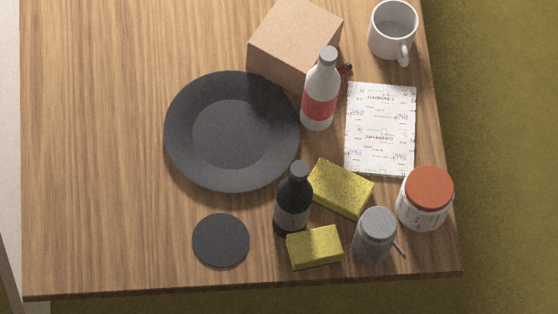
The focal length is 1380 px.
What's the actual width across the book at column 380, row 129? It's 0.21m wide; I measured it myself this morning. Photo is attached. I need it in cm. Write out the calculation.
Real size = 21.0 cm (your figure)
There's nothing to calculate: the width is 21.0 cm.
